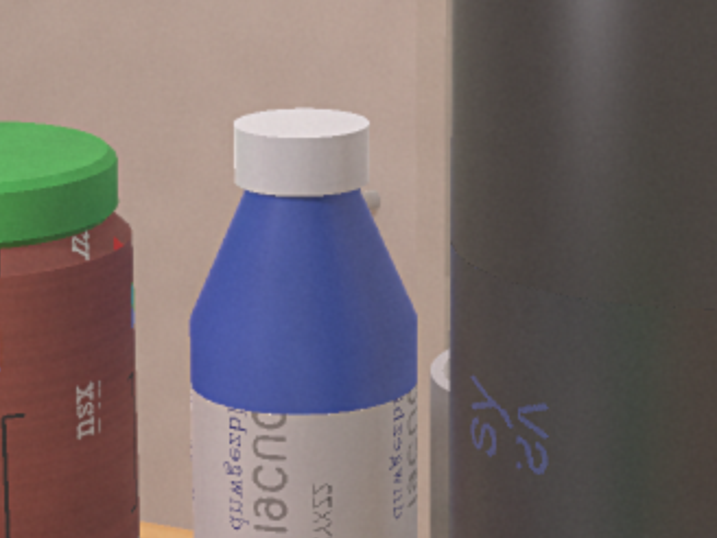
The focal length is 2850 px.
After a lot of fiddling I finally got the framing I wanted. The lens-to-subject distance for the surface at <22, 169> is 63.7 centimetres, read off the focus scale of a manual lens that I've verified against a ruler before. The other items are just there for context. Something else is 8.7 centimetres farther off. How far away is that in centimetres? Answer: 72.4 centimetres.
